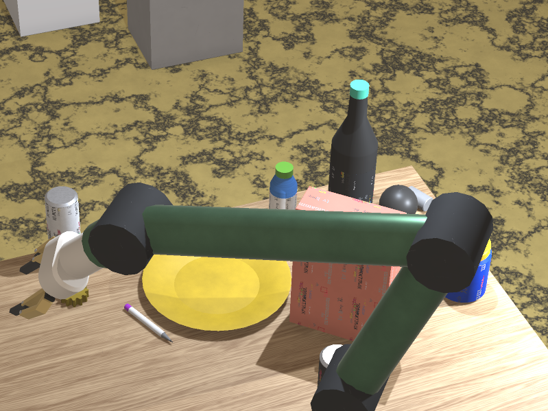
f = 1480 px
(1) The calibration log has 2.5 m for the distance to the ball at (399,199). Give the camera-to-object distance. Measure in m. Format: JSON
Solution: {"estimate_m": 2.5}
